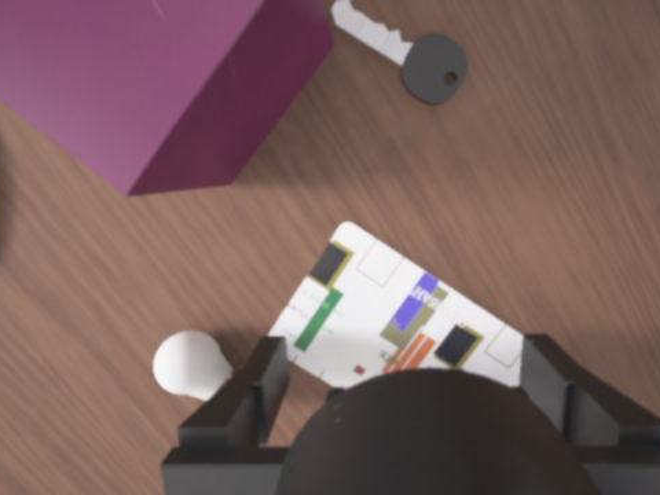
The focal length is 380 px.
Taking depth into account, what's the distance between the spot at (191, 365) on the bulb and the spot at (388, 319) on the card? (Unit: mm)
65
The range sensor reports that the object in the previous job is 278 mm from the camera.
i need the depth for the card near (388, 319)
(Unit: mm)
131
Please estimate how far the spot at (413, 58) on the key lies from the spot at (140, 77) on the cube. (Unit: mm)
76
